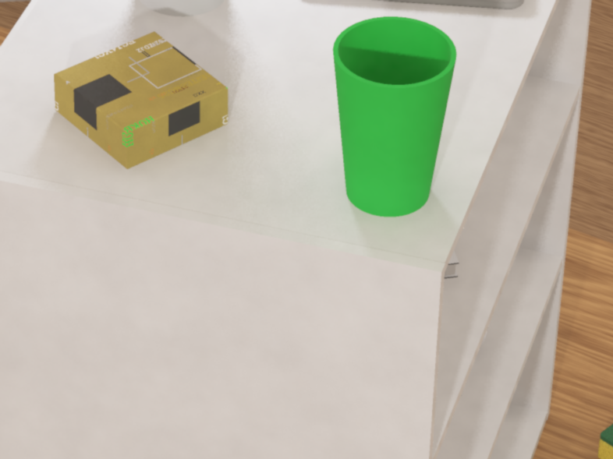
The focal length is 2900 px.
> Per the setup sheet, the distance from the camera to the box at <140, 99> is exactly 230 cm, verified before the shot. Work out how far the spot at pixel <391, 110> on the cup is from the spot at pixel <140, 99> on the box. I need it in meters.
I get 0.23 meters.
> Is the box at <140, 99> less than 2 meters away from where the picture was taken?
no
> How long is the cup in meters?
0.15 meters.
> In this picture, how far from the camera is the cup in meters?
It's 2.18 meters away.
